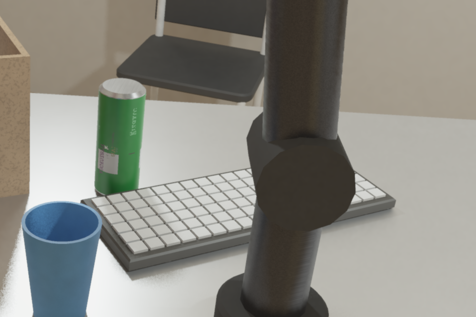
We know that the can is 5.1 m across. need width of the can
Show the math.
5.1 m can't be right, so I'll go by the picture.
Distance from the camera ≈ 89.6 cm
Edge pixels: (96, 135), (141, 138)
Span in pixels = √((141 − 96)² + (138 − 135)²) = 45 px
Focal length ≈ 790 px
True span = distance from the camera × span in pixels ÷ focal length = 89.6 × 45 ÷ 790 = 5.1 cm
